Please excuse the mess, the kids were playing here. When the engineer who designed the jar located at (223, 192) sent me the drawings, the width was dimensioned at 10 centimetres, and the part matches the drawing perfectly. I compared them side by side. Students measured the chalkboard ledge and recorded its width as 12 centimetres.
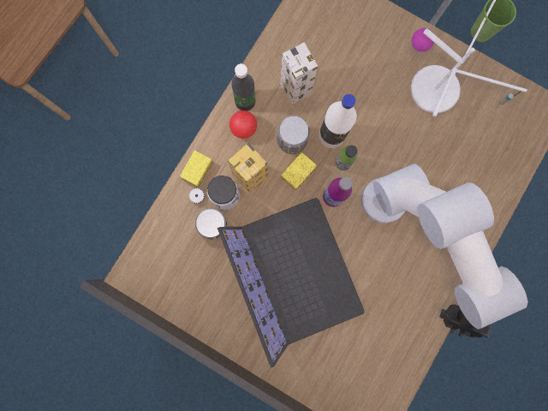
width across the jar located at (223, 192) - 10 centimetres
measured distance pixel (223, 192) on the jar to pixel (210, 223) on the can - 13 centimetres
